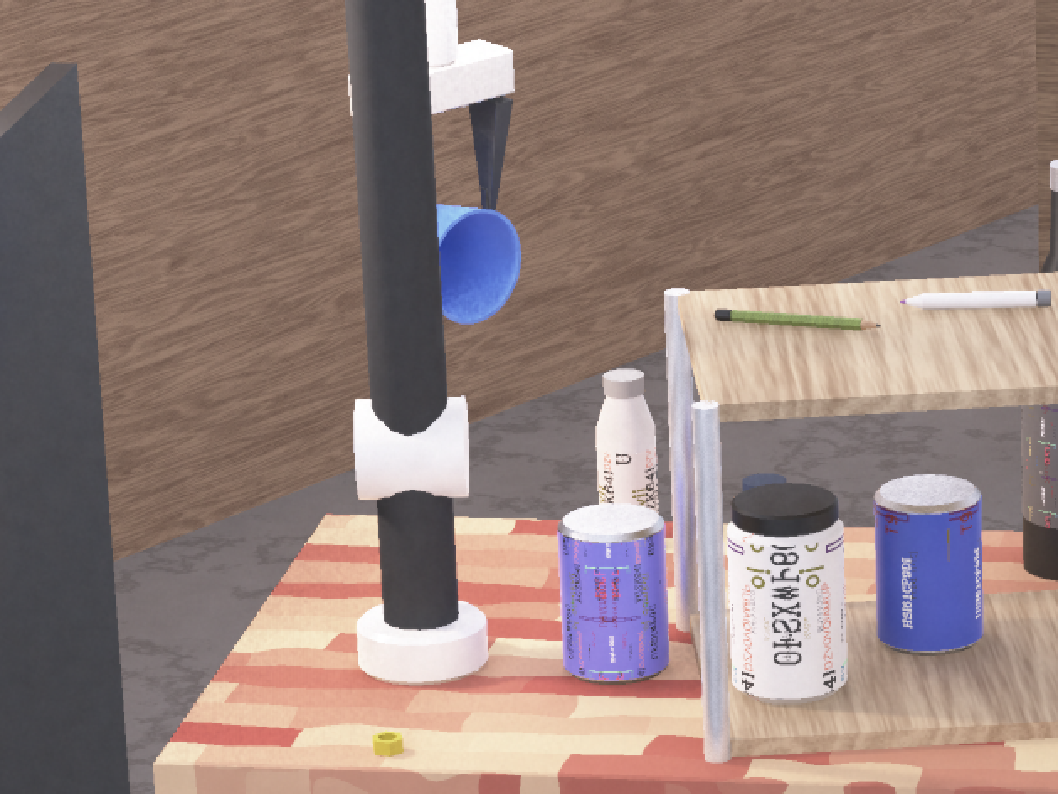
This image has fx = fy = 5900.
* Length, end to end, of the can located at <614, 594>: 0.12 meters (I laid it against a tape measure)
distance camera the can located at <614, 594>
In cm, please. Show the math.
Real span ≈ 12.0 cm (given)
Endpoints: (610, 503), (618, 683)
Apparent span = sqrt((618 - 610)^2 + (683 - 503)^2) = 180 px
Distance = focal length * real span / apparent span = 5900 * 12.0 / 180 = 393.3 cm
